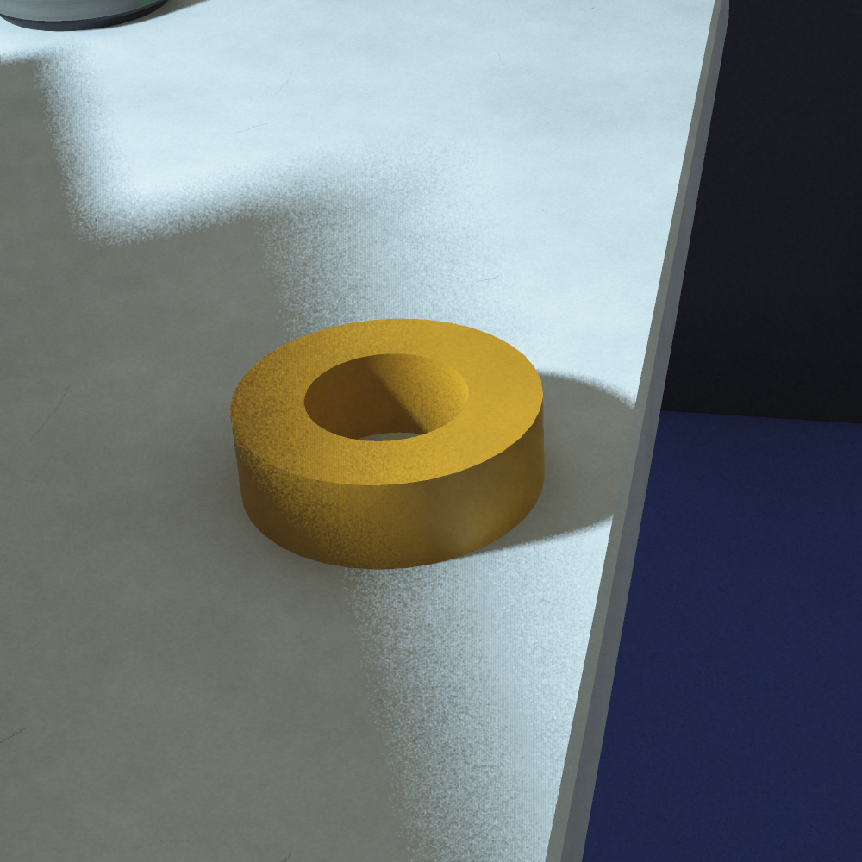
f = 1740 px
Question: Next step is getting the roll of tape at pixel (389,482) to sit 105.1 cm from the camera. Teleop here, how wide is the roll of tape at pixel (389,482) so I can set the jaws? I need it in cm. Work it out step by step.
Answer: Depth: about 33.0 cm
Endpoints: (235, 452), (543, 435)
Span in the image = sqrt((543 - 235)^2 + (452 - 435)^2) = 308 px
Physical span = depth * span in the image / focal length = 33.0 * 308 / 1740 = 5.8 cm
